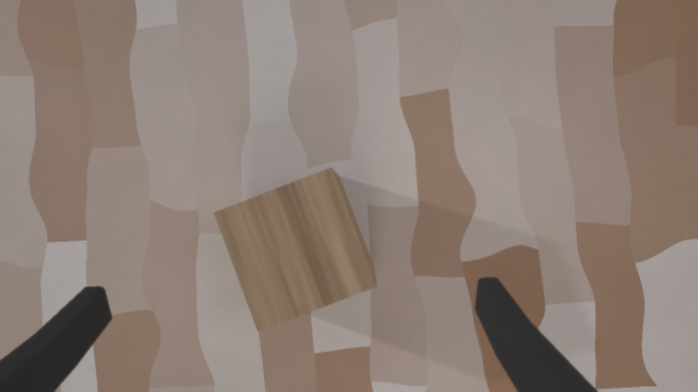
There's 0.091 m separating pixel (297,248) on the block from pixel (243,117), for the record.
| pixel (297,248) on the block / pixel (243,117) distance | 0.091 m |
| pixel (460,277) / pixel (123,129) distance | 0.194 m |
